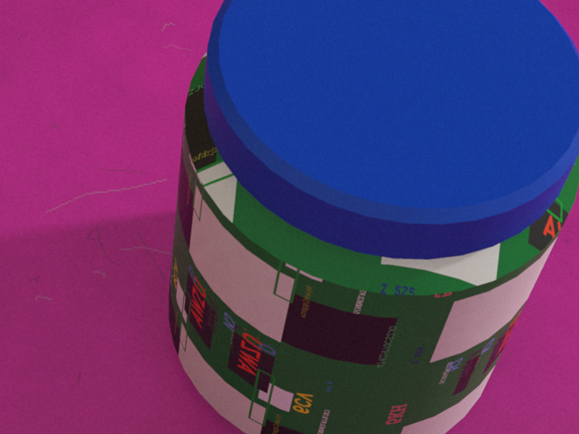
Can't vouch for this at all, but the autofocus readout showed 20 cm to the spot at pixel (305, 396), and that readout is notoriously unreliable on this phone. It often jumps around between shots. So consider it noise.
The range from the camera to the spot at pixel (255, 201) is 25 cm.
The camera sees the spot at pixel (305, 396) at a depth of 28 cm.
